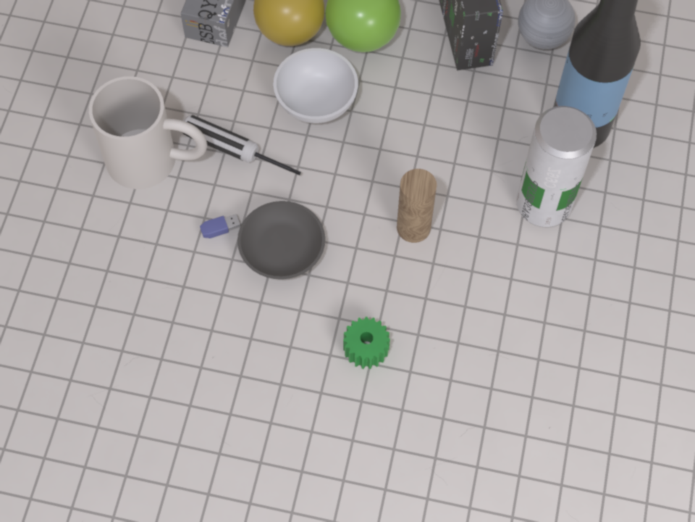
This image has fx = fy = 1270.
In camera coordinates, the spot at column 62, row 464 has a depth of 1.092 m.
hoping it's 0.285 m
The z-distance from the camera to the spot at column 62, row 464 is 1.092 m.
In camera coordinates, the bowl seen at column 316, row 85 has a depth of 1.259 m.
